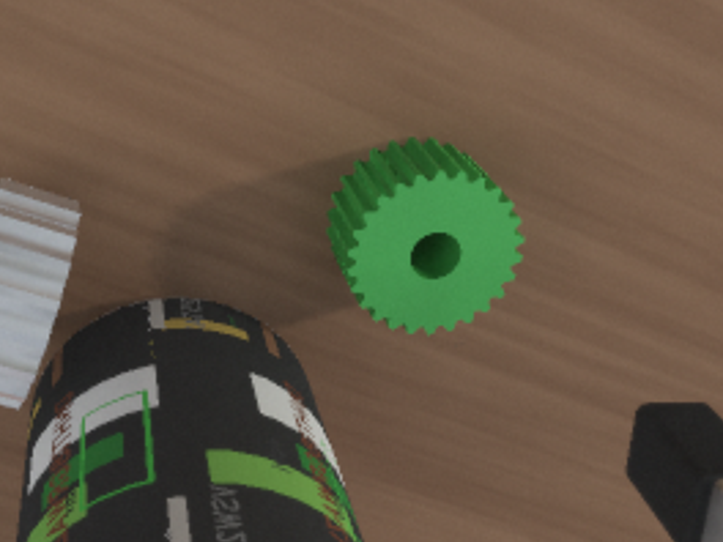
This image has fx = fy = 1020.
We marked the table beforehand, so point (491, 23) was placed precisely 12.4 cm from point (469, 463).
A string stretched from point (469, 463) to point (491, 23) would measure 12.4 cm.
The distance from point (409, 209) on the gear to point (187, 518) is 9 cm.
